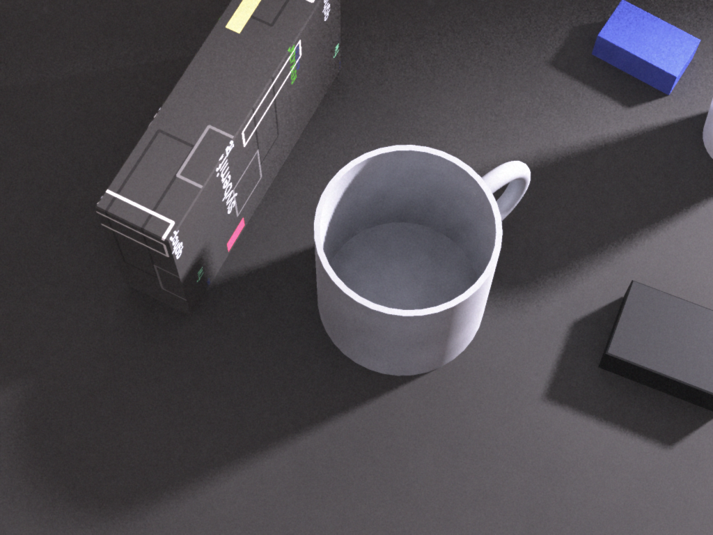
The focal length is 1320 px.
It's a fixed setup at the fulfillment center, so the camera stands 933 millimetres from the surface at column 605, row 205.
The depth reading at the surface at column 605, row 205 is 933 millimetres.
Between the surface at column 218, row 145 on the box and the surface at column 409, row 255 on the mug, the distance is 171 millimetres.
